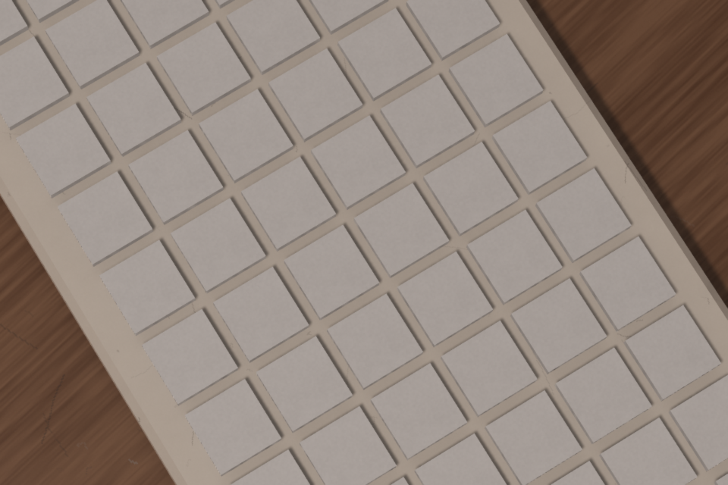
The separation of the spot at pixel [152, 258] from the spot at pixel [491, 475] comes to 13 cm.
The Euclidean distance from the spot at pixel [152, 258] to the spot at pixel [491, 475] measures 13 cm.
